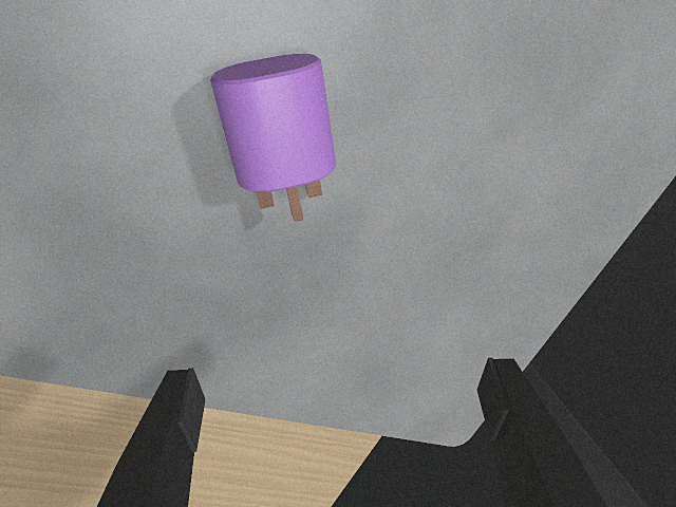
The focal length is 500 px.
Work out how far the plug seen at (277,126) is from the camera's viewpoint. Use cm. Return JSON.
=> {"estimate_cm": 17.9}
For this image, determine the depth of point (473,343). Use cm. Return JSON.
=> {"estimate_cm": 30.9}
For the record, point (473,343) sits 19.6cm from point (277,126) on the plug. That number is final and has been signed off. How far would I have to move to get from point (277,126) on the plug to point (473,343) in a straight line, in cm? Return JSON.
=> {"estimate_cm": 19.6}
